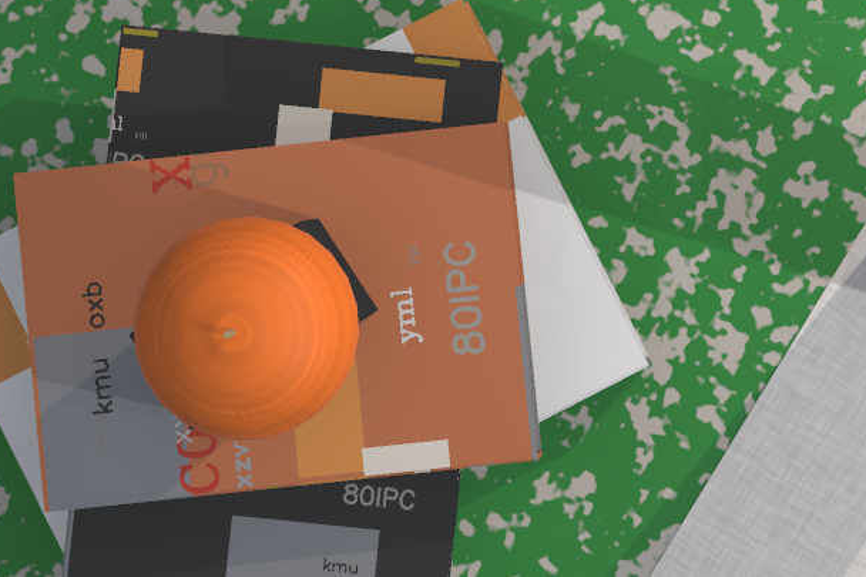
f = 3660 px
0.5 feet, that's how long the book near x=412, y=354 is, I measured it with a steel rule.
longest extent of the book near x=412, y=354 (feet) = 0.5
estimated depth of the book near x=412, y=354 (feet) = 3.7
